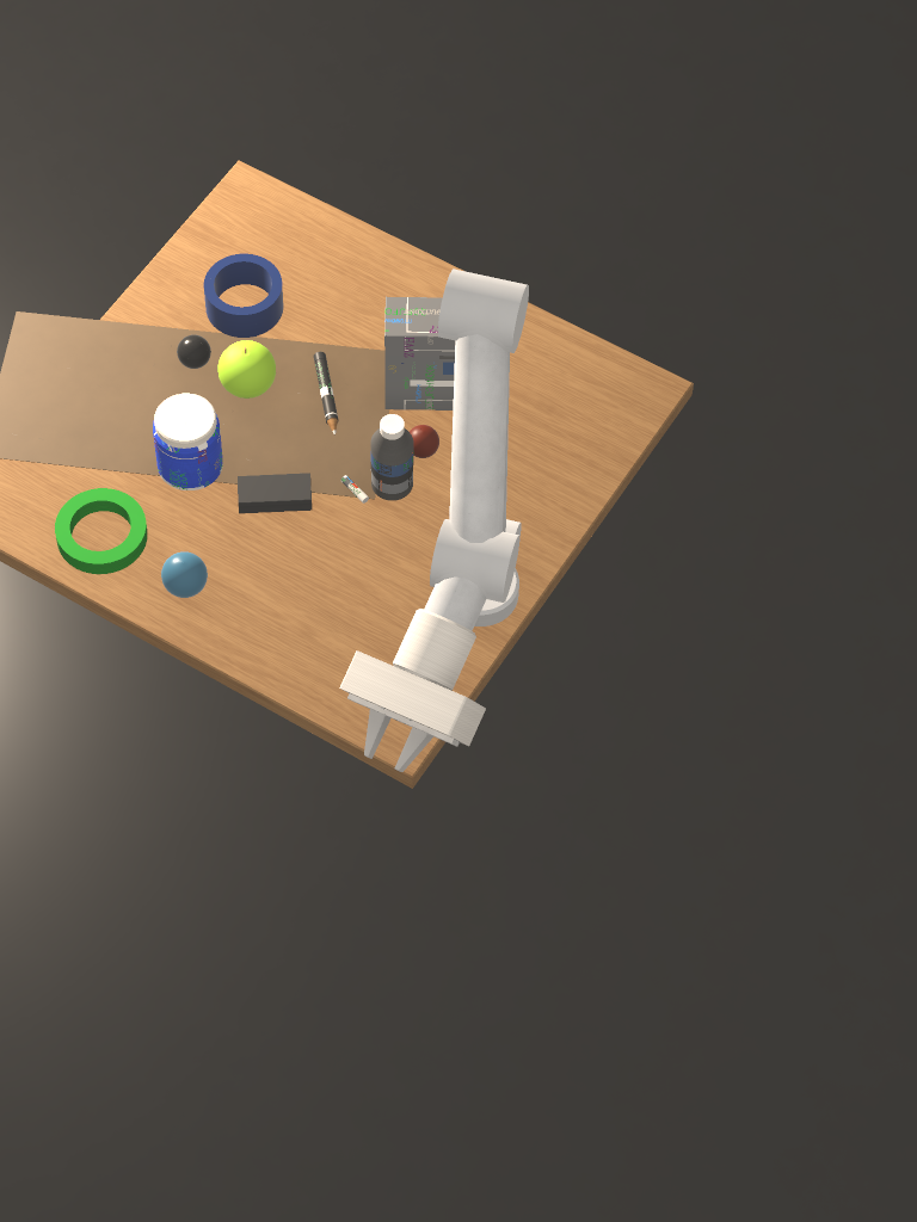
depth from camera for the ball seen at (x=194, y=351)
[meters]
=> 3.56 m
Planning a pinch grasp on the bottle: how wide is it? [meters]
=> 0.05 m
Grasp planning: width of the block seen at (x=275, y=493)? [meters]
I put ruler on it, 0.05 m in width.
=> 0.05 m
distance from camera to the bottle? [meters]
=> 3.7 m
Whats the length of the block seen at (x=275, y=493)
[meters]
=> 0.1 m
